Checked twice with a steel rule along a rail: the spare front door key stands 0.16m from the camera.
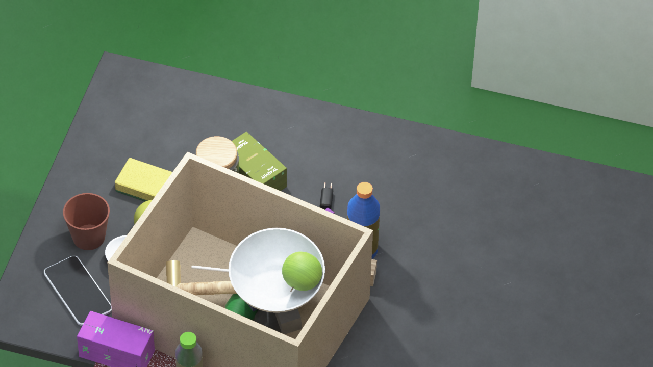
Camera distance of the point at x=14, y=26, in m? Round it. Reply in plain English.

The point at x=14, y=26 is at a depth of 6.3m.

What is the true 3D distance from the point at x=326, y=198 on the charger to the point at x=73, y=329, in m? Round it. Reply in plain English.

The segment joining the point at x=326, y=198 on the charger and the point at x=73, y=329 has a length of 0.6m.

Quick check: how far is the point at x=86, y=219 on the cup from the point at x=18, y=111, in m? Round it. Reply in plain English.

Straight-line distance, the point at x=86, y=219 on the cup to the point at x=18, y=111: 1.3m.

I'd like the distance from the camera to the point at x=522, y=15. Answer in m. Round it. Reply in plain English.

The point at x=522, y=15 is at a depth of 5.9m.

